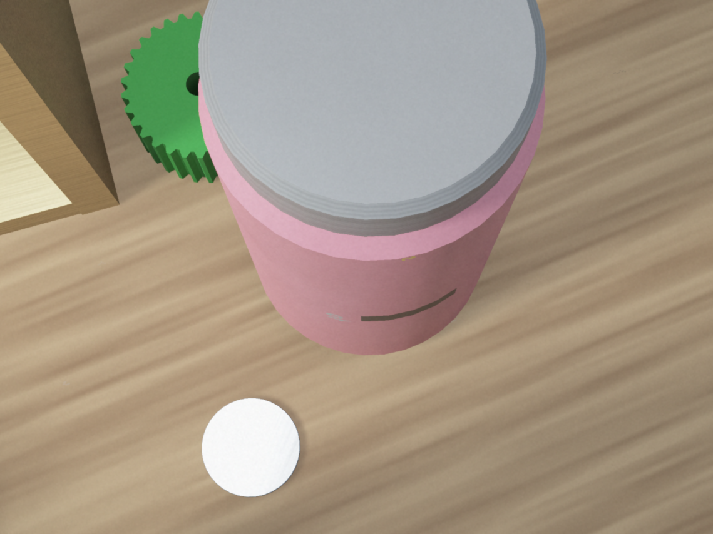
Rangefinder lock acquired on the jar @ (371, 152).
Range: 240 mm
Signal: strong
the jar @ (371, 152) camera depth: 240 mm.
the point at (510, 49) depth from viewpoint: 245 mm.
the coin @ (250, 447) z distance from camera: 397 mm.
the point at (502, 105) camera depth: 242 mm.
